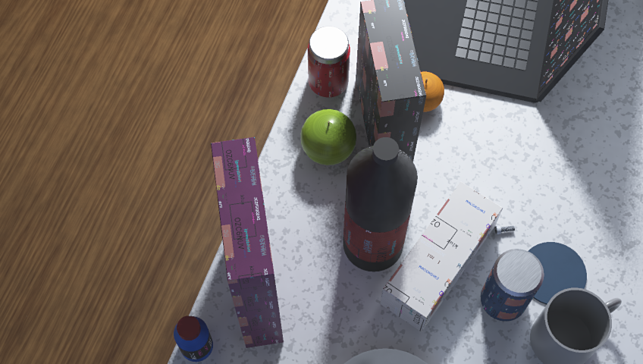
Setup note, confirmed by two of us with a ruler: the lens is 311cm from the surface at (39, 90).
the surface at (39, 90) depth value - 311cm
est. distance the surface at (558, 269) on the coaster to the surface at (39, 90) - 190cm
